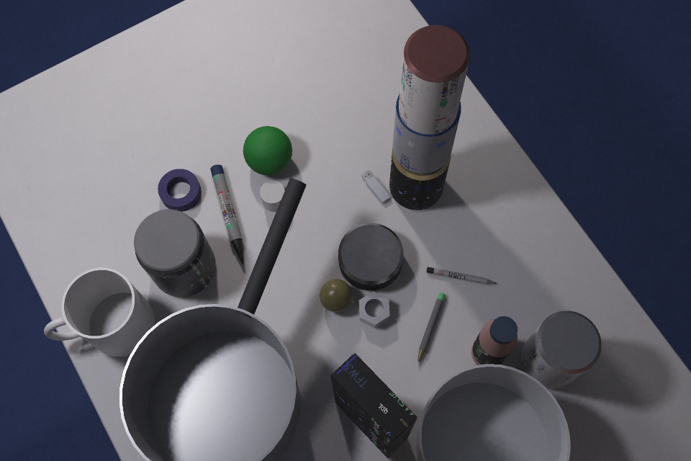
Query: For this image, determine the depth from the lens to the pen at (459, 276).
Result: 43.3in
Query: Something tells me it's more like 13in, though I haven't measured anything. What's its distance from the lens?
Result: 43.3in
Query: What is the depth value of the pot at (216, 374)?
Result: 41.9in
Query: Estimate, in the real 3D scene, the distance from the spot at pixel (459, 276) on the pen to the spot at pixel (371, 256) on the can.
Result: 4.8in
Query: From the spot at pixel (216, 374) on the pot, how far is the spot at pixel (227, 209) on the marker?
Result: 8.7in
